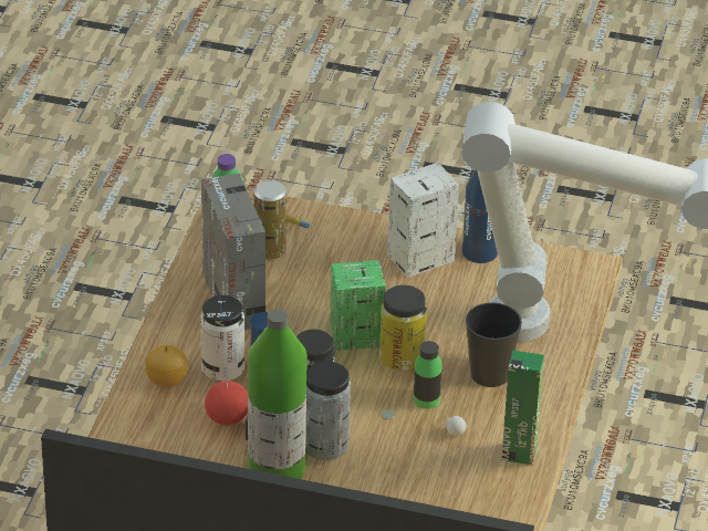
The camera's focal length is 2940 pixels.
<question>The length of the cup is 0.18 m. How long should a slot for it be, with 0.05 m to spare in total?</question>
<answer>0.23 m</answer>
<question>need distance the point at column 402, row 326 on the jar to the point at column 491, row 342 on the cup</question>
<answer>about 0.2 m</answer>
